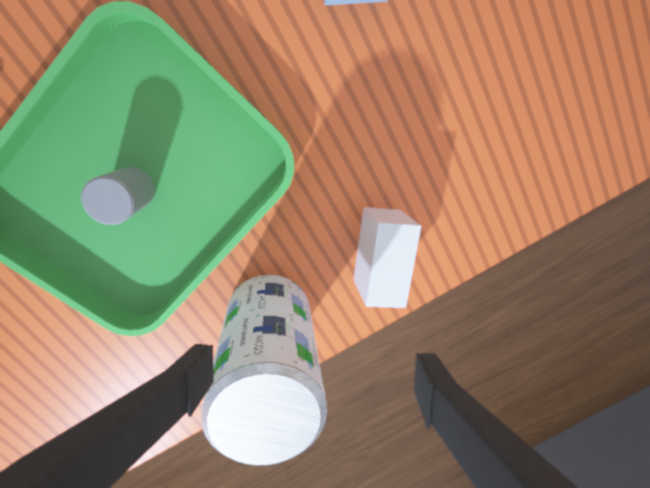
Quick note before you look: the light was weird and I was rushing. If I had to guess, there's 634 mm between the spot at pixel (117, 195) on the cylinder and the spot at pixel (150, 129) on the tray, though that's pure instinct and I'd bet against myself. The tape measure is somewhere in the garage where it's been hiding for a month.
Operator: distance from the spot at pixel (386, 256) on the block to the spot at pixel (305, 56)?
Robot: 146 mm
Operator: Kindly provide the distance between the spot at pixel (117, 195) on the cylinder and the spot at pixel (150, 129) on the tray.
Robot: 58 mm
